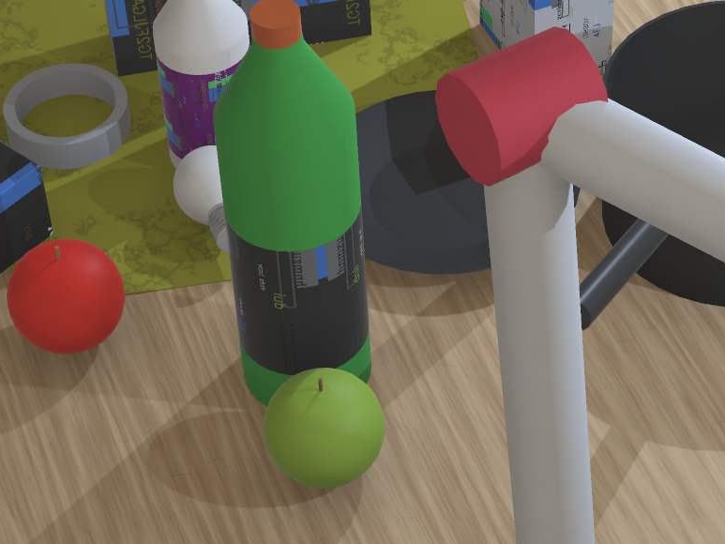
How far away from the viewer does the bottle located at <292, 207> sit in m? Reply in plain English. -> Looks like 1.53 meters.
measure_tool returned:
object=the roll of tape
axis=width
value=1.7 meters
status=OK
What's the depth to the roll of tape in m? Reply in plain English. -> It's roughly 1.89 meters from the lens.
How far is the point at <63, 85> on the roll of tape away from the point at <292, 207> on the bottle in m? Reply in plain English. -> Close to 0.43 meters.
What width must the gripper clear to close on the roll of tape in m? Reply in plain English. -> I think there's been a mix-up: it looks like 0.09 meters, not 1.7 meters.
